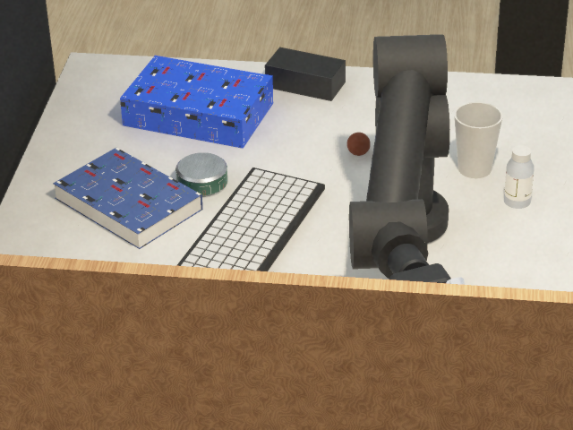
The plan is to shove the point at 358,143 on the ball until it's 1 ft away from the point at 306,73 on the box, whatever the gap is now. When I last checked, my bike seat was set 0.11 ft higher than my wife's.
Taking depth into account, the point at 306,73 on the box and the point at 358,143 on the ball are 0.7 ft apart.
